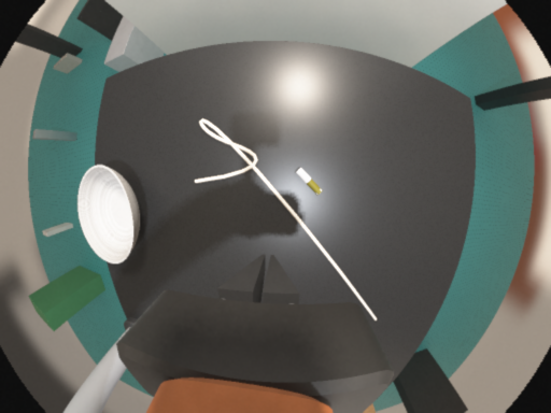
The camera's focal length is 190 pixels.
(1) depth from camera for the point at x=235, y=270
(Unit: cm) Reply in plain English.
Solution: Its depth is about 29 centimetres.
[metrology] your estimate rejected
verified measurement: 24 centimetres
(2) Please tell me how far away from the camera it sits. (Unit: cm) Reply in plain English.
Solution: 24 centimetres.
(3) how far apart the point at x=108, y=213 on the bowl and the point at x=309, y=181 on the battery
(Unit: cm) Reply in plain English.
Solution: It comes to 31 centimetres.
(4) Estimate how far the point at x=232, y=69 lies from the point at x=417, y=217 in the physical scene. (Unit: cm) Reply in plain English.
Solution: 32 centimetres
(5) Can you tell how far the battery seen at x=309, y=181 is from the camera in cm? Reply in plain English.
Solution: 21 centimetres from the camera.
